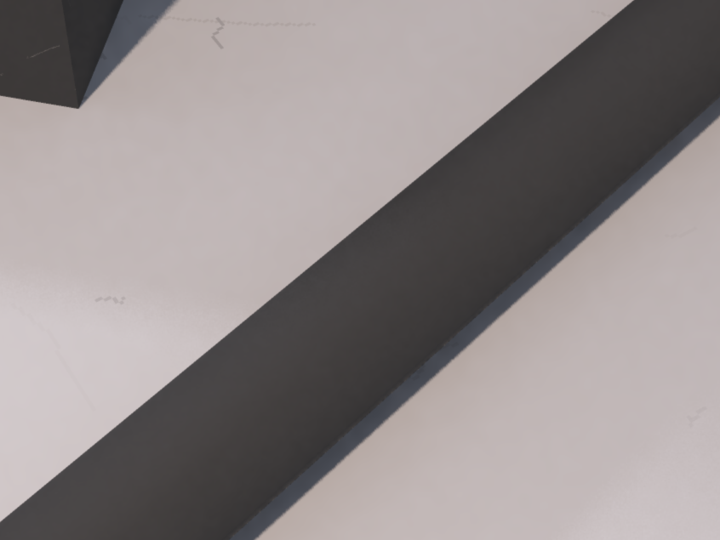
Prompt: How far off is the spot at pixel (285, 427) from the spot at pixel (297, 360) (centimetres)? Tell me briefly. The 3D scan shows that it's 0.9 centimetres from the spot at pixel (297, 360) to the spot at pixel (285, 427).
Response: Using the given value, 0.9 cm.

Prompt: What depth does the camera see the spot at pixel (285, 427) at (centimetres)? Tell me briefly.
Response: Depth: 20.9 cm.

